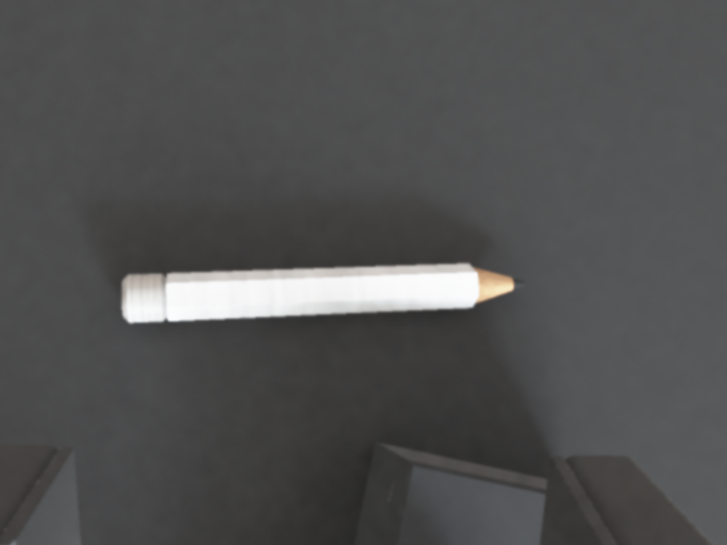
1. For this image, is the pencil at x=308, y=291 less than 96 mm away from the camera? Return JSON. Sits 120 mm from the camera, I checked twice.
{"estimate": false}
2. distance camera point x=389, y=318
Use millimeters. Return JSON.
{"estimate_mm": 130}
